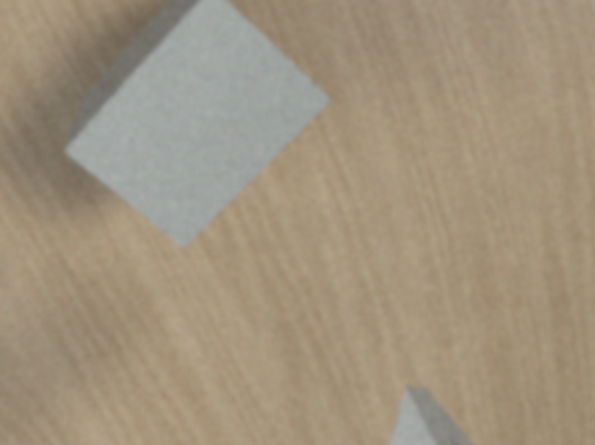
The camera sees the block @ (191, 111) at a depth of 11.6 cm.
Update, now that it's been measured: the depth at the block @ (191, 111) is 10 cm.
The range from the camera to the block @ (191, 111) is 10 cm.
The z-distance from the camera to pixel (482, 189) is 16.1 cm.
